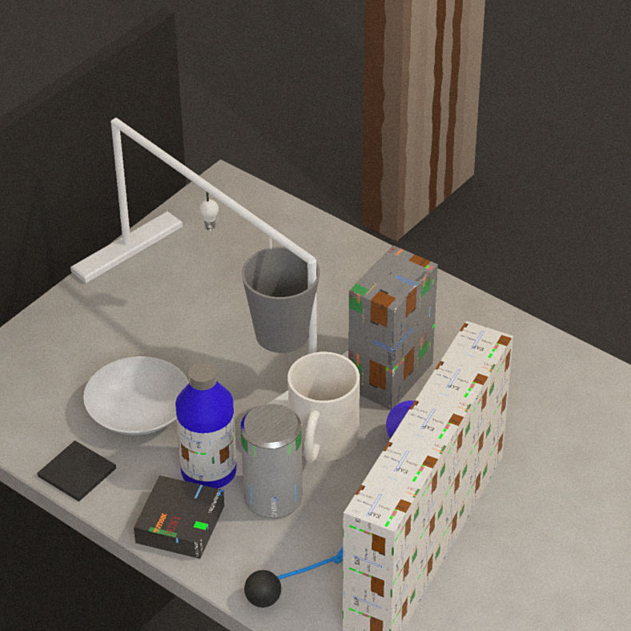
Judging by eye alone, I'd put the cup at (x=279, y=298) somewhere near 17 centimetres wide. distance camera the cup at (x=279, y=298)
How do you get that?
Actual size: about 7.6 cm
Edges: (246, 293), (312, 305)
Apparent size = sqrt((312 - 246)^2 + (305 - 293)^2) = 67 px
Focal length: about 1900 px
Depth = focal length * actual size / apparent size = 1900 * 7.6 / 67 = 215.5 cm
